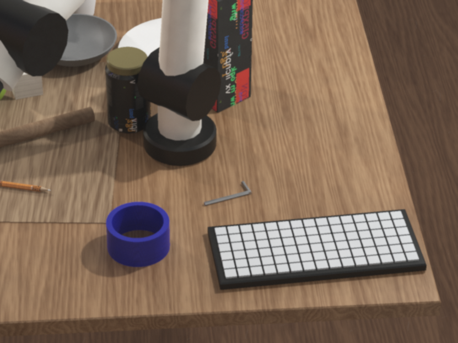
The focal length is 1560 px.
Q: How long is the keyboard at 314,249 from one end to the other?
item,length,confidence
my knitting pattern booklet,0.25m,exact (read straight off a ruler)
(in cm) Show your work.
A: Distance from the camera ≈ 227.5 cm
Edges: (213, 258), (416, 239)
Apparent size = √((416 − 213)² + (258 − 239)²) = 204 px
Actual size = distance from the camera × apparent size ÷ focal length = 227.5 × 204 ÷ 1560 = 29.8 cm
